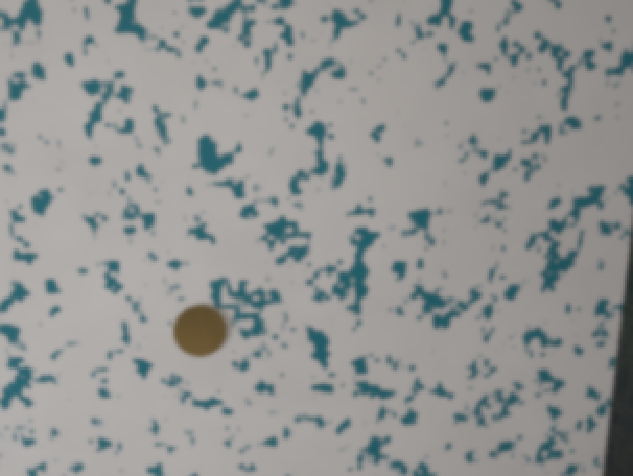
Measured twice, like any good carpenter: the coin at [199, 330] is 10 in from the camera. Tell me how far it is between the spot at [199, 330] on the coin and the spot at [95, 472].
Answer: 3.2 in
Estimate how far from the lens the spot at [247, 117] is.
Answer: 9.8 in
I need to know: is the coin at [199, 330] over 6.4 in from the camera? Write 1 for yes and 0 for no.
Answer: 1
